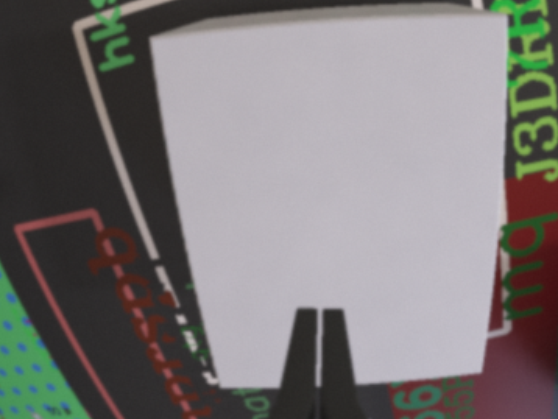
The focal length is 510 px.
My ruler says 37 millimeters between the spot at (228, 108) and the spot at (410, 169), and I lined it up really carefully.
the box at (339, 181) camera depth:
98 millimeters
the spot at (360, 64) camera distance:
88 millimeters
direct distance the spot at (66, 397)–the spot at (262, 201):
171 millimeters
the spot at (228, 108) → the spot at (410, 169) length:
37 millimeters
